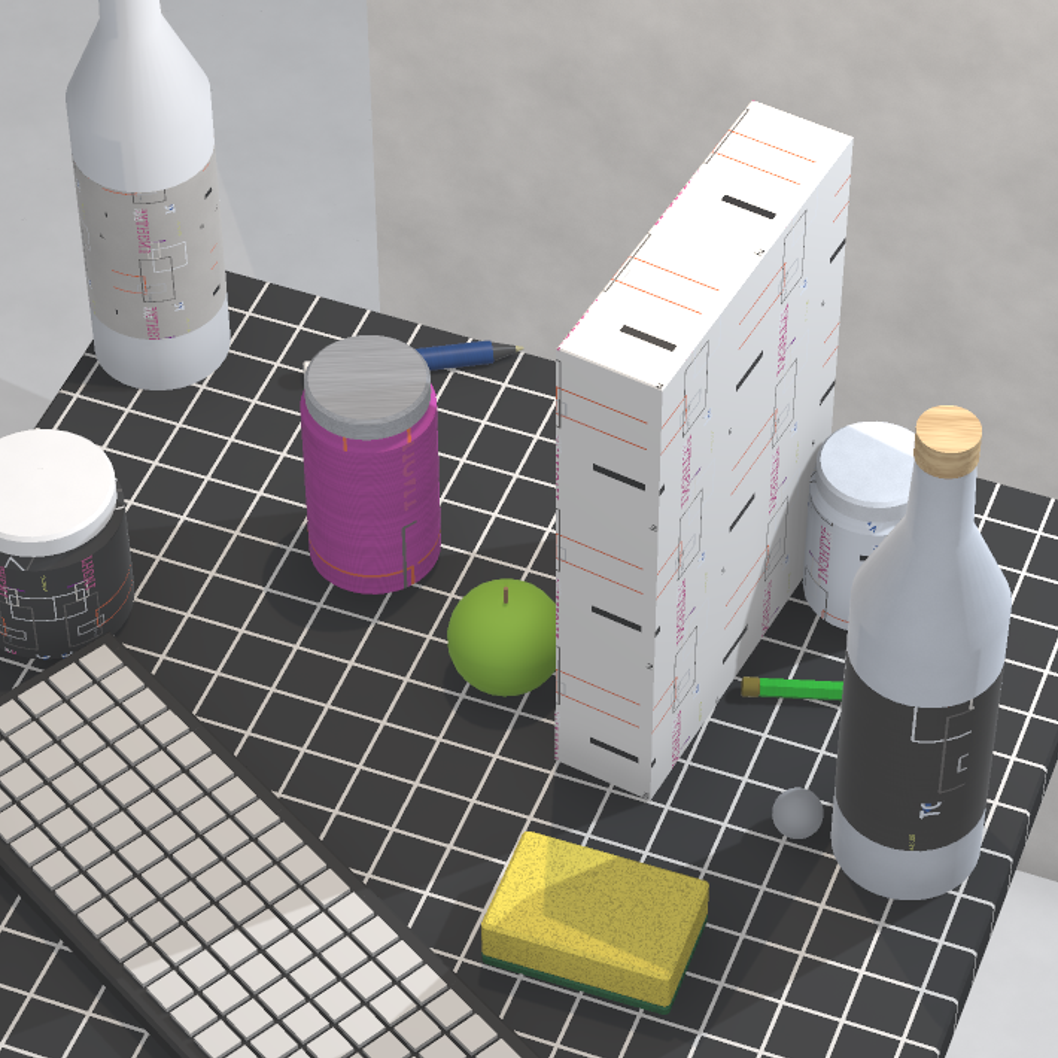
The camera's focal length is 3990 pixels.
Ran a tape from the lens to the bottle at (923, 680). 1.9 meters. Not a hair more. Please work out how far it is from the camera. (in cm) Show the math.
Depth ≈ 190.0 cm, as given
So the depth is 190.0 cm.
